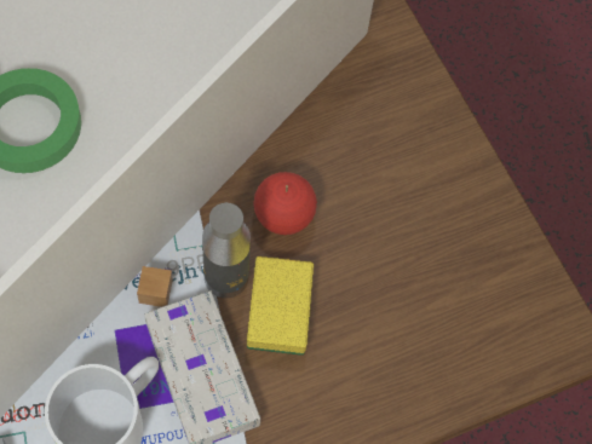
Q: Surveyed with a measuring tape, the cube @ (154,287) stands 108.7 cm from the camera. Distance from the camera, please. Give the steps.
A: Depth: about 108.7 cm (as stated)
No estimate is needed, so the answer is 108.7 cm.
